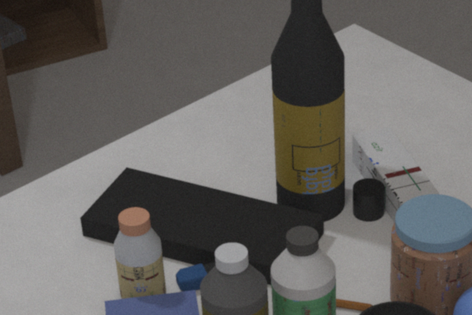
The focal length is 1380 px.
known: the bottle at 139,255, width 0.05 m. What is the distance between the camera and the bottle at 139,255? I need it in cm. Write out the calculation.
Actual span ≈ 5.0 cm (as stated)
Opposite edges: (114, 254), (161, 249)
Span in pixels = sqrt((161 - 114)^2 + (254 - 249)^2) = 47 px
Distance = focal length * actual span / span in pixels = 1380 * 5.0 / 47 = 146.8 cm
